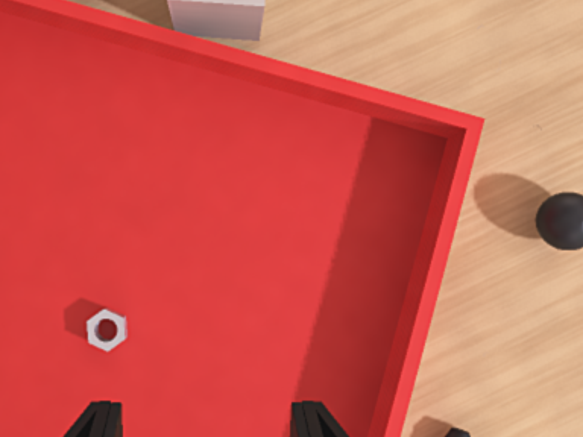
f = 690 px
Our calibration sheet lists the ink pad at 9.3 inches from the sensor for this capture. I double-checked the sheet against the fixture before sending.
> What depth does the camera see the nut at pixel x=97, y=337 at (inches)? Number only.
14.1
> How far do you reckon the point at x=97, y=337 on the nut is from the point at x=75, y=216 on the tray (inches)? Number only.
2.6
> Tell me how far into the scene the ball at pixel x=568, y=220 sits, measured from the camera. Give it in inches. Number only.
14.4
